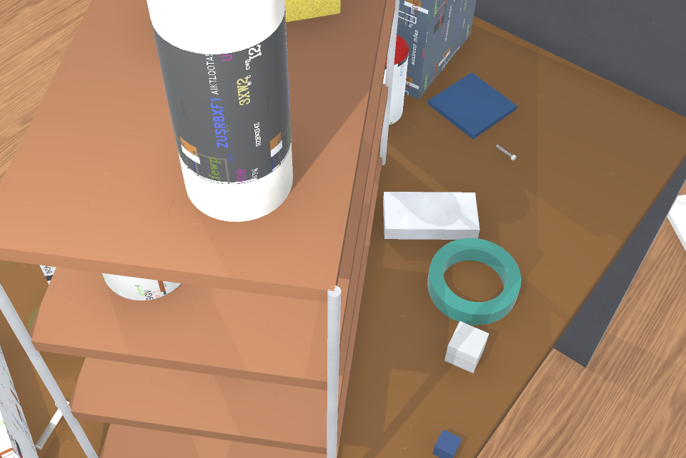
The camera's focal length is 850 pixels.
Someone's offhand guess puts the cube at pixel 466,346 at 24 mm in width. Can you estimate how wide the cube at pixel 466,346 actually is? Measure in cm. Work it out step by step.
Distance from the camera: about 94.5 cm
Opposite edges: (450, 340), (482, 353)
Span in the image = sqrt((482 - 450)^2 + (353 - 340)^2) = 35 px
Physical span = distance from the camera * span in the image / focal length = 94.5 * 35 / 850 = 3.9 cm
